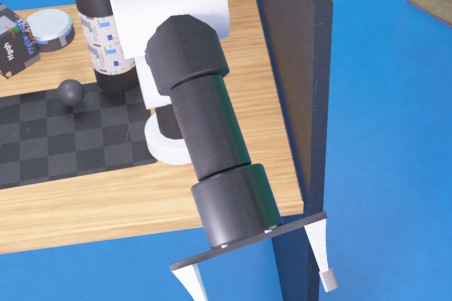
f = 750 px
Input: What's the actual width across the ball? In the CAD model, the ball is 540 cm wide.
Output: 540 cm can't be right. It looks like about 4 cm.
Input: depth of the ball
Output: 118 cm.
